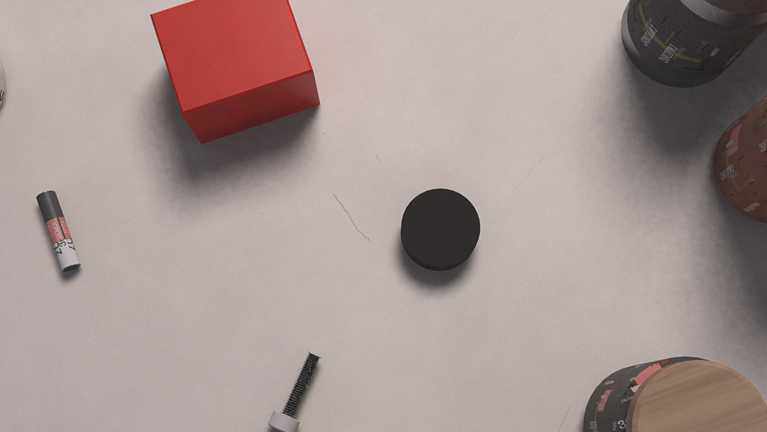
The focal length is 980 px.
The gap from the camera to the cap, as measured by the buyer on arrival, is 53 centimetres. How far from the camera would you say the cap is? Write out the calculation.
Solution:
Depth = 53.0 cm (as stated)
Answer: 53.0 cm
